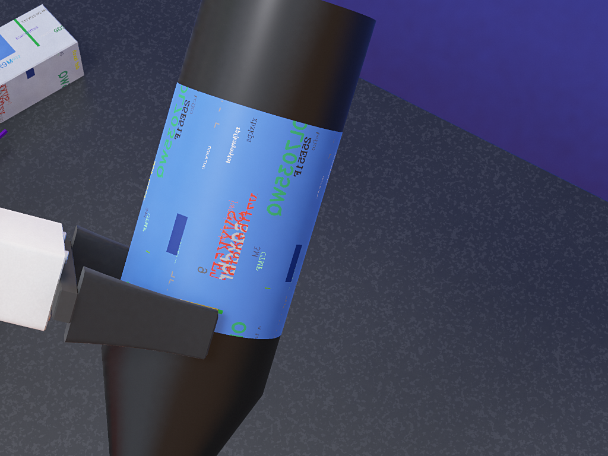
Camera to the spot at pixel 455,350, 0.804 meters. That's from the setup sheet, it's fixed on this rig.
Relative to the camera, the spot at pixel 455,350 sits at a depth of 0.804 meters.
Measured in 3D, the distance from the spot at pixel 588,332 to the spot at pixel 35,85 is 0.402 meters.
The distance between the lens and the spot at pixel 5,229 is 0.435 meters.
